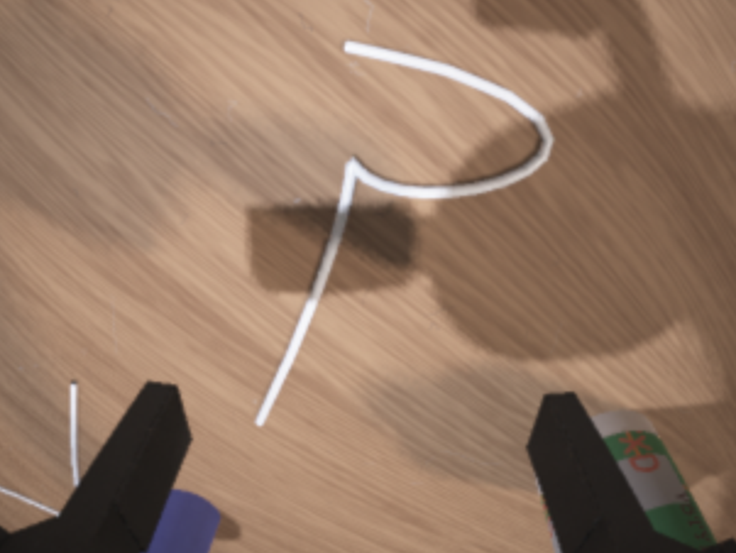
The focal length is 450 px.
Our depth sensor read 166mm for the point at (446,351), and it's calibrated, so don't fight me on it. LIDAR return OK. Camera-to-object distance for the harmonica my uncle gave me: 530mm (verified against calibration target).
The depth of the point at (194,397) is 185mm.
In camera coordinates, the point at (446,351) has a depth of 166mm.
